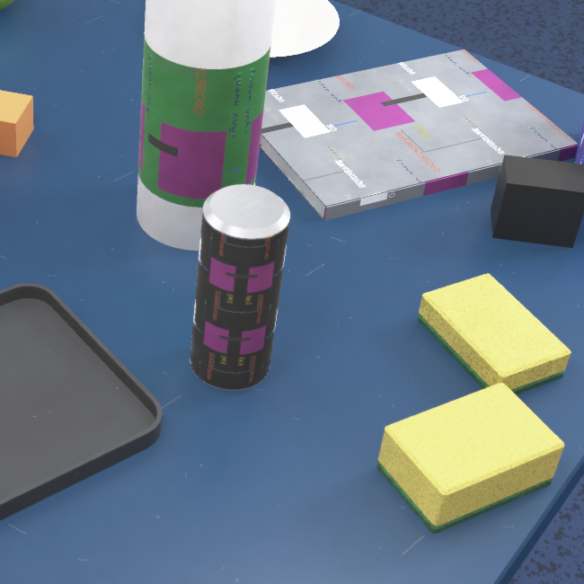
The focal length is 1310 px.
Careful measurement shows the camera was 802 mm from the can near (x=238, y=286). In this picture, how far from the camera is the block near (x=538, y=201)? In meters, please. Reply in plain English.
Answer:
That's 0.978 m.
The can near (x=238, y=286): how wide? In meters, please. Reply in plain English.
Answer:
0.051 m
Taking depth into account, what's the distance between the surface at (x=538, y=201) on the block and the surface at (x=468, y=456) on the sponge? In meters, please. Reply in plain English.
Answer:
I get 0.277 m.
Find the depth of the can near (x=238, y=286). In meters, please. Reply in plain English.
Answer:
The camera is 0.802 m from the can near (x=238, y=286).
